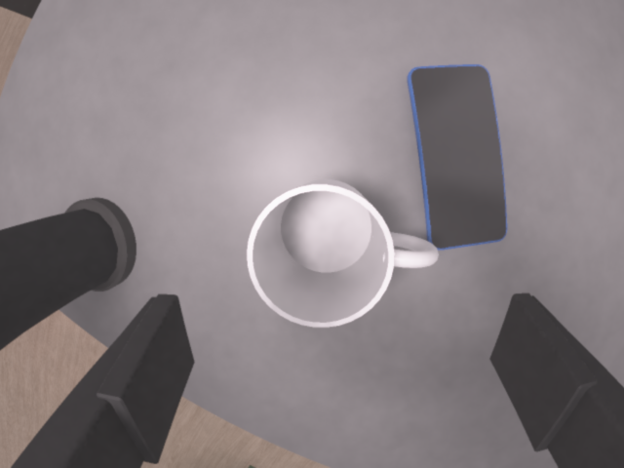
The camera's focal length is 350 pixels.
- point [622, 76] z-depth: 23.4cm
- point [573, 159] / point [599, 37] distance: 13.9cm
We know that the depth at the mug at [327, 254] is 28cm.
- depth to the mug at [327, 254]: 28cm
